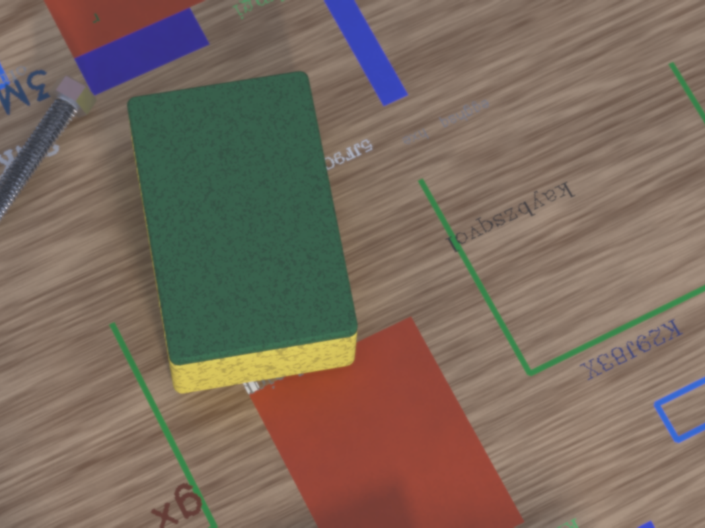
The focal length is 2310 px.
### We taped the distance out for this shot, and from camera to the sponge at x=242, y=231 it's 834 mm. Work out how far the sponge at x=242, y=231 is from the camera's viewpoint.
834 mm

